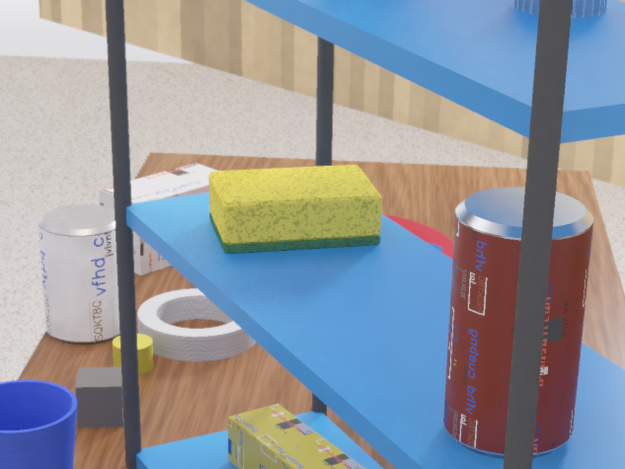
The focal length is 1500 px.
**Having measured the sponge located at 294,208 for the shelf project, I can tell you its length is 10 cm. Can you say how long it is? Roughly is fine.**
10 cm

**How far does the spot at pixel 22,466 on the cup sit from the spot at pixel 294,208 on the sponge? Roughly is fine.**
roughly 21 cm

